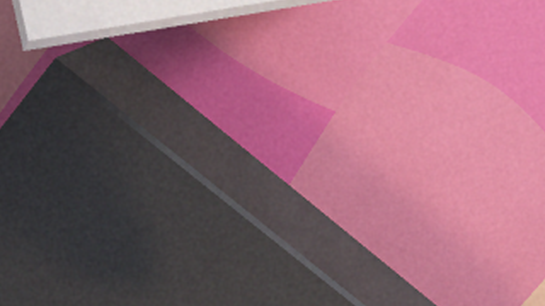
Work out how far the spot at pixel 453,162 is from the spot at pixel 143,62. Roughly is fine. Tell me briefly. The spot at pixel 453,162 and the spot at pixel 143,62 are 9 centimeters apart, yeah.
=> According to the information above, 9 centimeters.
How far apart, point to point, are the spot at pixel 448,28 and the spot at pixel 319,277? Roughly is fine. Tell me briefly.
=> 9 centimeters
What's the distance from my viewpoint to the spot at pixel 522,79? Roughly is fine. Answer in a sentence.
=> The depth is 23 centimeters.
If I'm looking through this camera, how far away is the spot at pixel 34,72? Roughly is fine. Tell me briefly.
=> 23 centimeters from the camera.
